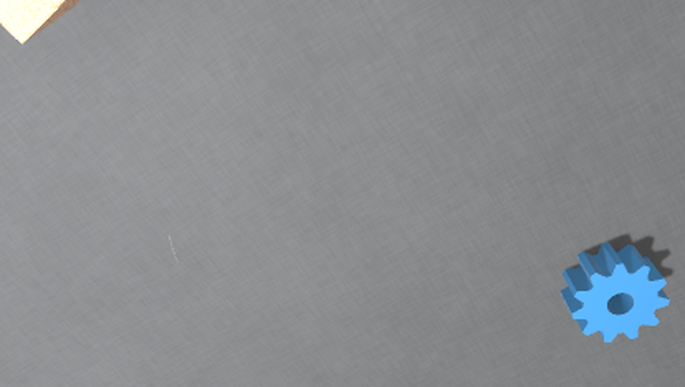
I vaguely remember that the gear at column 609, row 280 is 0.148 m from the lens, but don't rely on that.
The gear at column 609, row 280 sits 0.388 m from the camera.
